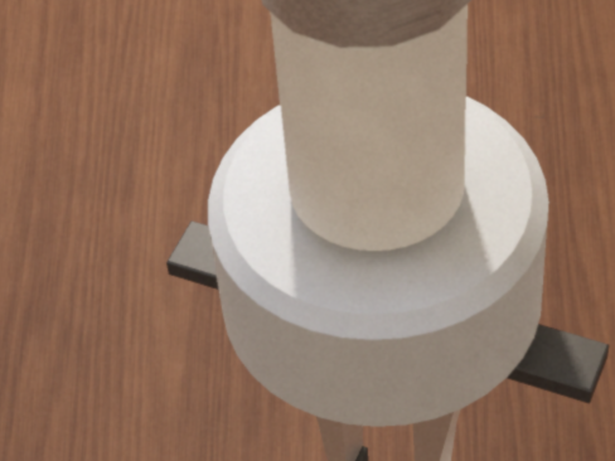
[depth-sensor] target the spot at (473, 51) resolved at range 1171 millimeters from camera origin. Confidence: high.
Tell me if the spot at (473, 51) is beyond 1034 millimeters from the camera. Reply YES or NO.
YES
